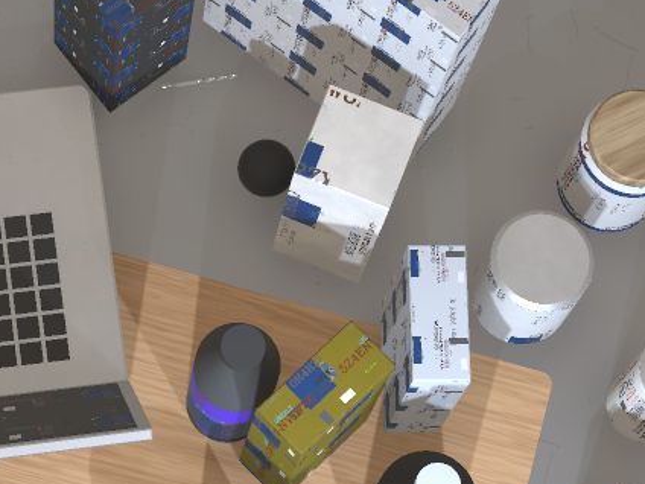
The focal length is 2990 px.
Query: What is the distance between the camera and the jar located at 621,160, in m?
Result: 2.11 meters.
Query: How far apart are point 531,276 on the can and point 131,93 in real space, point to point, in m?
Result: 0.34 meters.
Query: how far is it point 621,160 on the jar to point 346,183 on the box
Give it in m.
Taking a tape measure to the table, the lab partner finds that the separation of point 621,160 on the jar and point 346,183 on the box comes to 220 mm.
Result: 0.22 meters.
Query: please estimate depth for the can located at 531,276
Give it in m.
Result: 2.11 meters.
